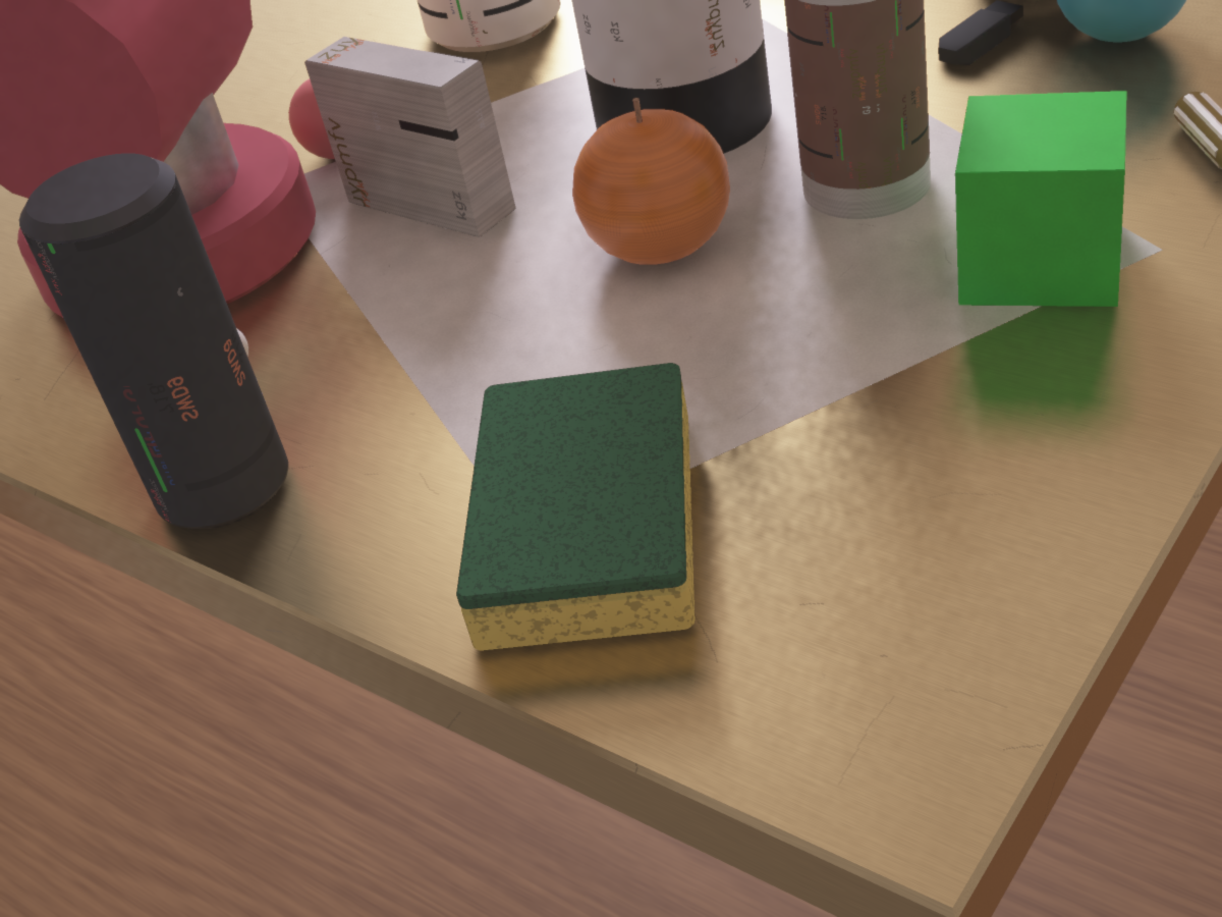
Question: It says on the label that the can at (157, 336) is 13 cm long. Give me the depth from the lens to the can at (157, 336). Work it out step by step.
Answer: Real size ≈ 13.0 cm, as given
Edge pixels: (79, 163), (249, 515)
Apparent size = √((249 - 79)² + (515 - 163)²) = 391 px
Focal length ≈ 1510 px
Distance from the camera = focal length · real size / apparent size = 1510 · 13.0 / 391 = 50.2 cm
